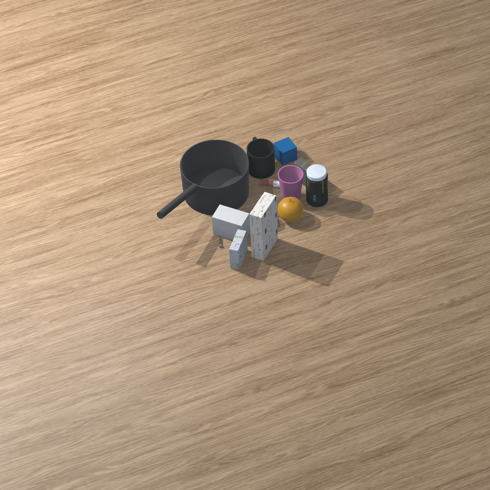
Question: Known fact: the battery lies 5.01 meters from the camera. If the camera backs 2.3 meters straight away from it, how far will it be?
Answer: 7.31 meters

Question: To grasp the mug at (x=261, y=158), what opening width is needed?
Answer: 0.08 meters

